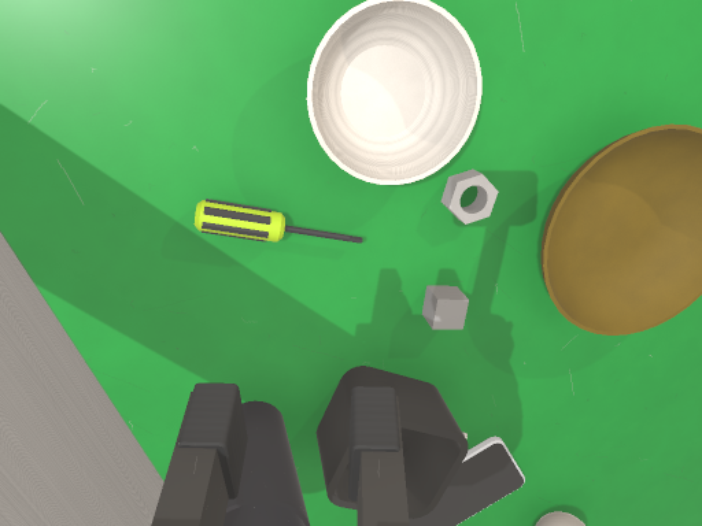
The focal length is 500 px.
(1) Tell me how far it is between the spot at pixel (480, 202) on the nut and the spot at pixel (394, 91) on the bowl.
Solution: 0.101 m.
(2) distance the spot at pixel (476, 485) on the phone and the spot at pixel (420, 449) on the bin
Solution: 0.089 m.
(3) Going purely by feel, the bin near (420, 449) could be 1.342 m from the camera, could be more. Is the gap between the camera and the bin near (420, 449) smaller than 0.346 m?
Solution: No.
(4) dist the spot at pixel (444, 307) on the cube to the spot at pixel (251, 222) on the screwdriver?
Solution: 0.153 m.
